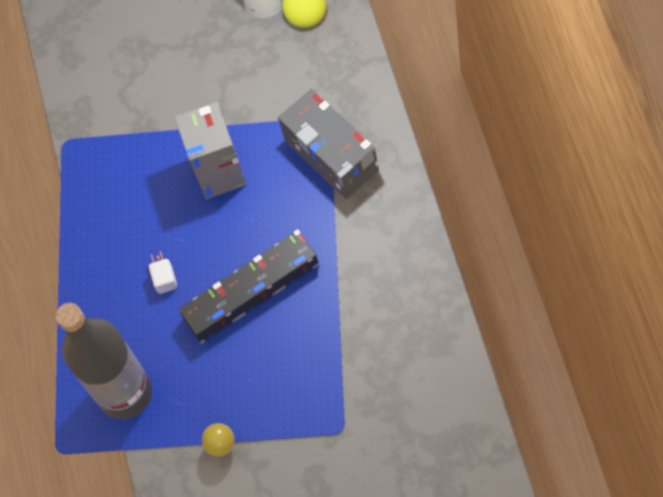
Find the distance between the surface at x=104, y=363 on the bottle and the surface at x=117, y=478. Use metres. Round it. 1 m
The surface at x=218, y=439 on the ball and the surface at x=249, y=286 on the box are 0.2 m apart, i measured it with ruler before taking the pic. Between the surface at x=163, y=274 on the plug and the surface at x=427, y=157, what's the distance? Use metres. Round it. 1 m
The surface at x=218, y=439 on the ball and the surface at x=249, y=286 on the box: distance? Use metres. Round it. 0.2 m
